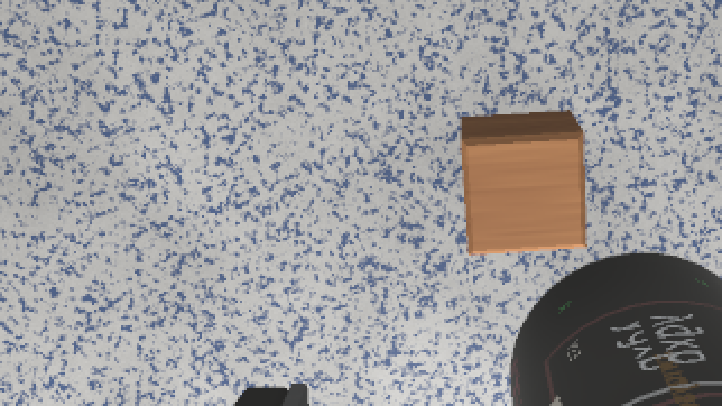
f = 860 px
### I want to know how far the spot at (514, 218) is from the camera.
Its depth is about 20.8 cm.

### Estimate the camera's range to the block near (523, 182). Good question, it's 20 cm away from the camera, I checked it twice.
Depth: 20 cm.

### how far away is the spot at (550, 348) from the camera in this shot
It's 20.6 cm away.

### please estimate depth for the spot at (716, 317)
Depth: 18.8 cm.

